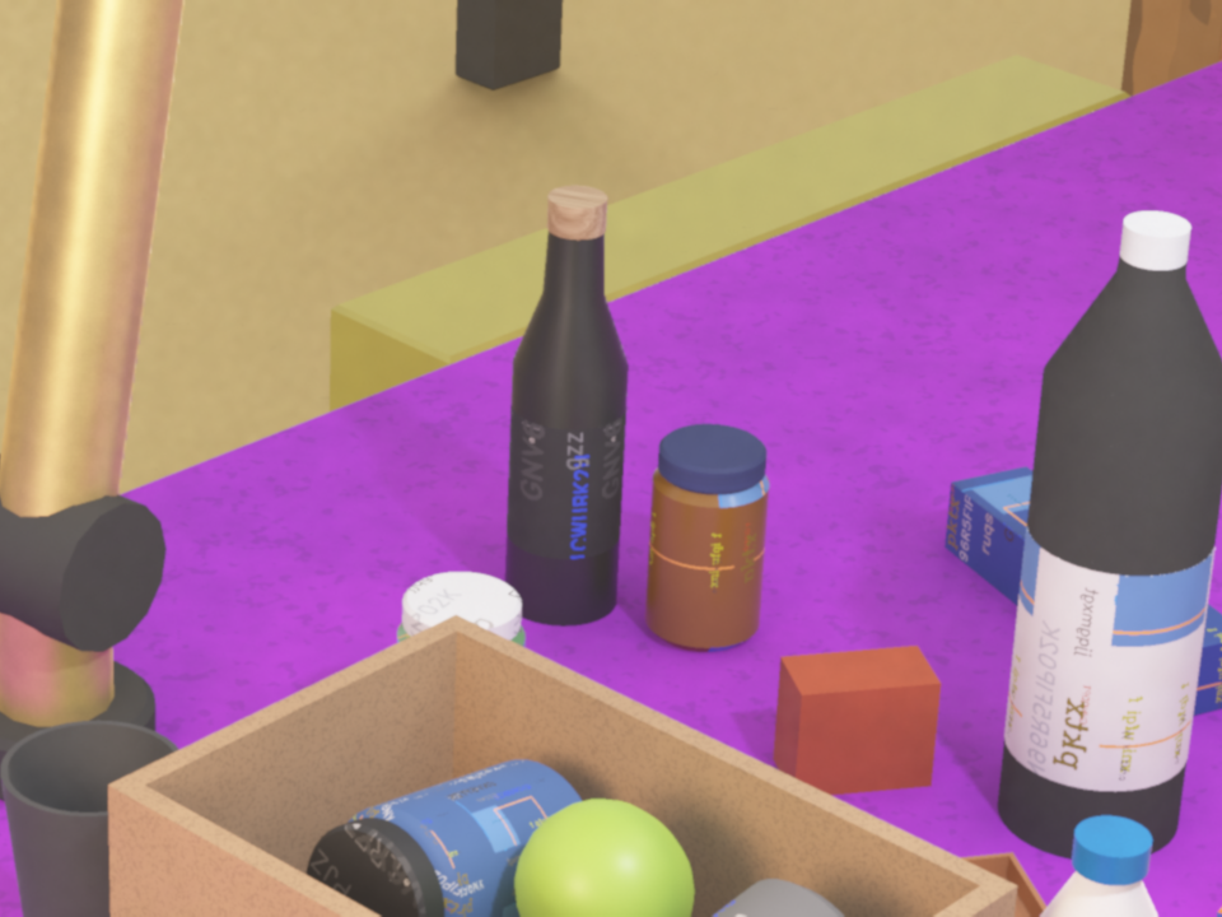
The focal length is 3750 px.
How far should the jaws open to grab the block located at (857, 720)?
It measures about 0.08 m.
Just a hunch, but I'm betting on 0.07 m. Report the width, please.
Roughly 0.08 m.
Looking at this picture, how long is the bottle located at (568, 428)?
It's about 0.24 m long.
